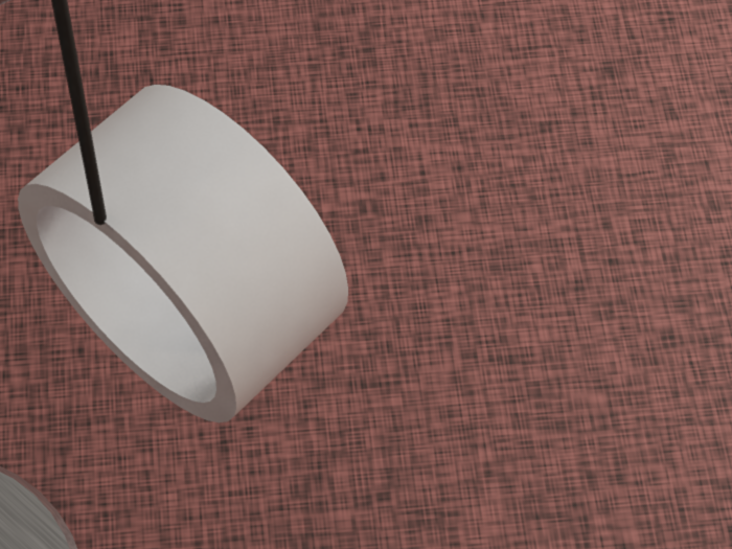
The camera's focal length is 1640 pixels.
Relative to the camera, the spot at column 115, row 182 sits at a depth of 45.2 cm.
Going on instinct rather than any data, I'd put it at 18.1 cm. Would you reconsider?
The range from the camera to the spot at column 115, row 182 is 45.2 cm.
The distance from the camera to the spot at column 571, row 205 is 75.9 cm.
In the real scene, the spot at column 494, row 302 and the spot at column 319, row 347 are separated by 8.1 cm, point to point.
